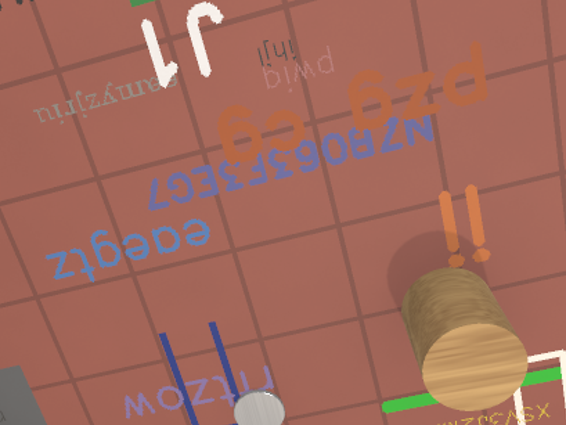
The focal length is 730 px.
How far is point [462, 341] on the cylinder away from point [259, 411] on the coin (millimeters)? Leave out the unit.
95
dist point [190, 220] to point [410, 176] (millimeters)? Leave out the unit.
79
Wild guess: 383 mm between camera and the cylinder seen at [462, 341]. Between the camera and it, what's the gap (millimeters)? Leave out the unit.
238
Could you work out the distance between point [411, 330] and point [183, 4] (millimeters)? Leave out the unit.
135
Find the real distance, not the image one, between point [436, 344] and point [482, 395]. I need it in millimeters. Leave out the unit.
26
